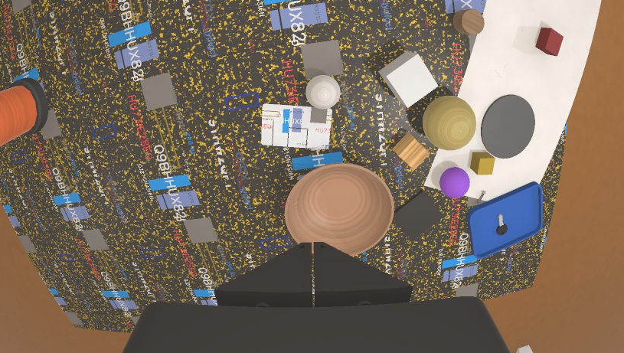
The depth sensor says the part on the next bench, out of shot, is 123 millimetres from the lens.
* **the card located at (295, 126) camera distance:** 411 millimetres
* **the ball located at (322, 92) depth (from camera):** 355 millimetres
